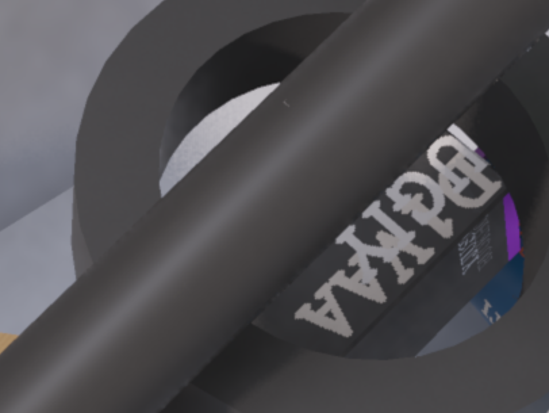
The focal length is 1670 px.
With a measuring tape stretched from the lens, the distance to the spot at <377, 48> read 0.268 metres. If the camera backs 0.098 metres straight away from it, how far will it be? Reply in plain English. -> It works out to 0.366 metres.
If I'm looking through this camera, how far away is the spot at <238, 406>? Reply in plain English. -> 0.291 metres from the camera.
